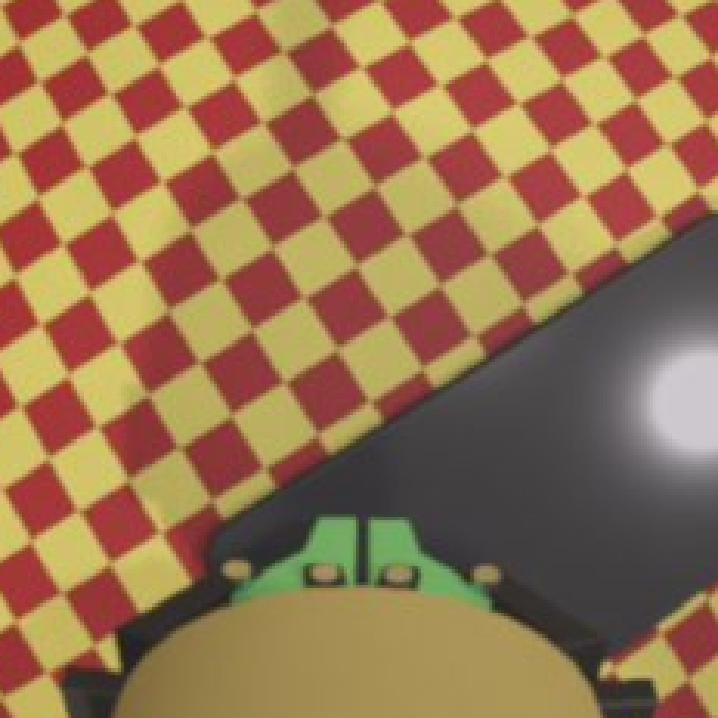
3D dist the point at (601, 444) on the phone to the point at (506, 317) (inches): 1.4
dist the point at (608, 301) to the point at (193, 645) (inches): 4.8
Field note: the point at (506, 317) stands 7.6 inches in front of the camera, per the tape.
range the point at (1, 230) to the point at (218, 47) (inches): 2.7
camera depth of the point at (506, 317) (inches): 7.6
